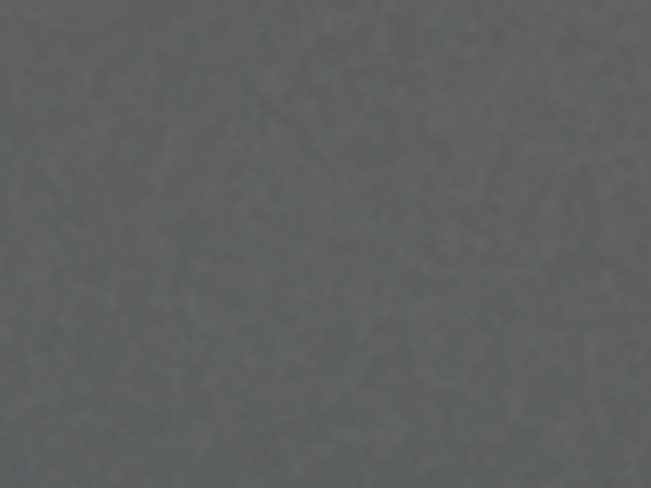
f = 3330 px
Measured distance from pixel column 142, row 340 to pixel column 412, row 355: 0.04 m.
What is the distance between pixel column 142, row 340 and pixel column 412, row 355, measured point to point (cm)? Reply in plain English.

The answer is 4 cm.

